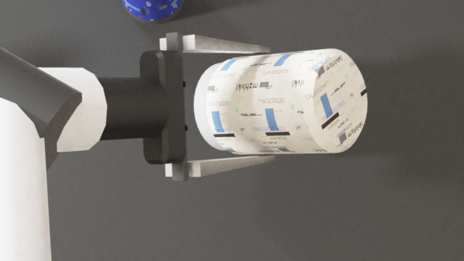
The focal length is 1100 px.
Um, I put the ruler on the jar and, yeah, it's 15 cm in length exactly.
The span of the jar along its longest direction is 15 cm.
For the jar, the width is 8.4 cm.
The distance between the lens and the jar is 89 cm.
